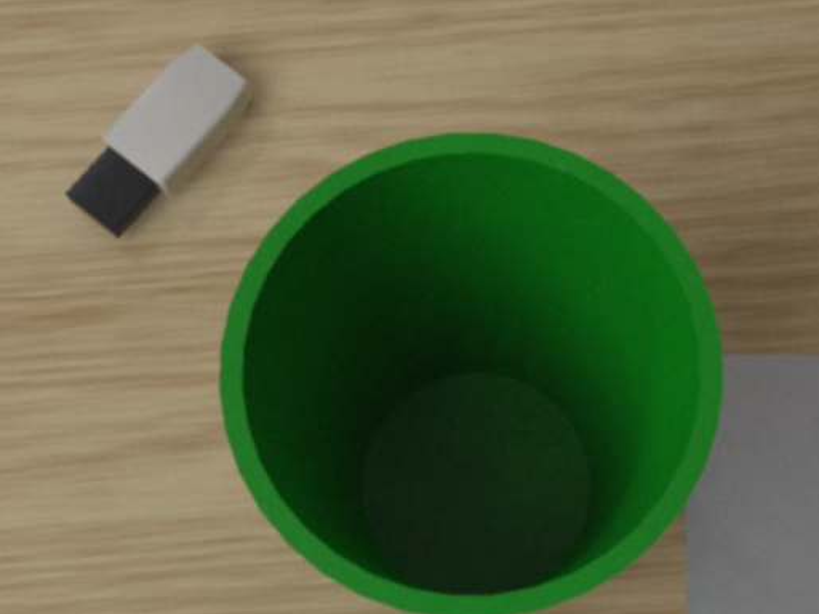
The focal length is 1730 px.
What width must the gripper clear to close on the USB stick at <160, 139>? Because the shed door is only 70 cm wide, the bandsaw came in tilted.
approx. 1.7 cm
